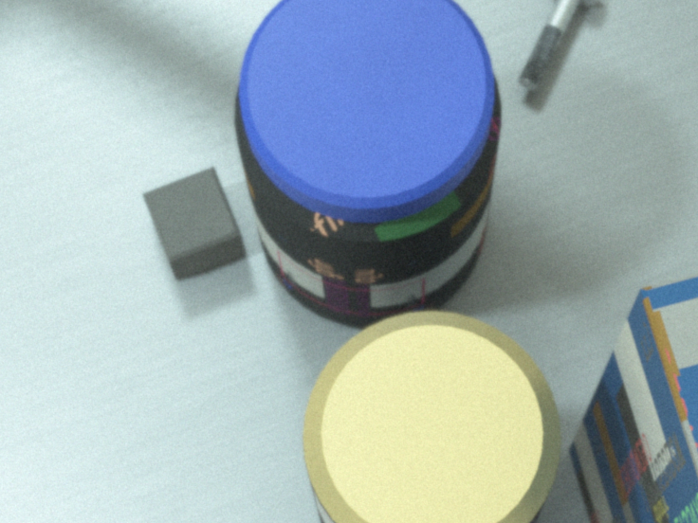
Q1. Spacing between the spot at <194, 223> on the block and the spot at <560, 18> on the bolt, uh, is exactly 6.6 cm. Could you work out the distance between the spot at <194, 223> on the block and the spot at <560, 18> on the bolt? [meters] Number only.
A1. 0.066

